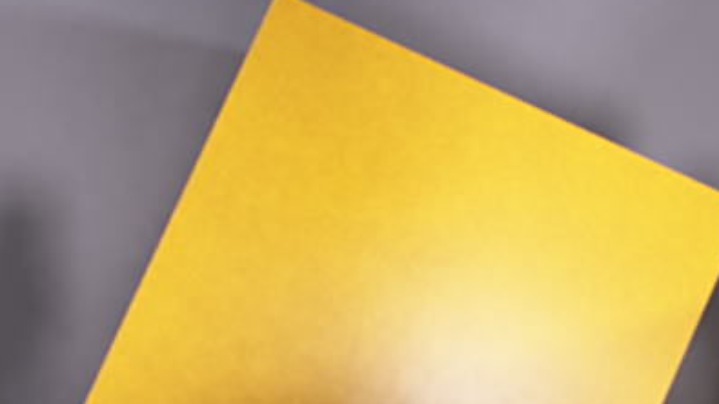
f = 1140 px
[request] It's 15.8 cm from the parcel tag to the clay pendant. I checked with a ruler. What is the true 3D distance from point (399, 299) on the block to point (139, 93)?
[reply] 8.1 cm
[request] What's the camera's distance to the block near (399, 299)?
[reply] 13.3 cm
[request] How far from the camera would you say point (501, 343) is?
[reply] 13.3 cm
